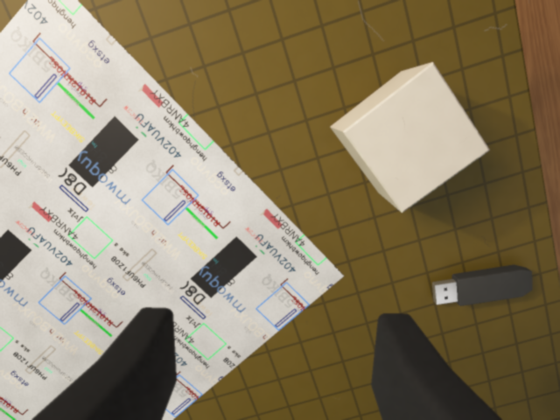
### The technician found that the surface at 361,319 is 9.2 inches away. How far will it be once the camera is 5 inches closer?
4.2 inches

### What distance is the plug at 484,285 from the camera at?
8.6 inches

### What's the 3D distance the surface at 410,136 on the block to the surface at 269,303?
4.8 inches

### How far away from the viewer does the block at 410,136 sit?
6.5 inches

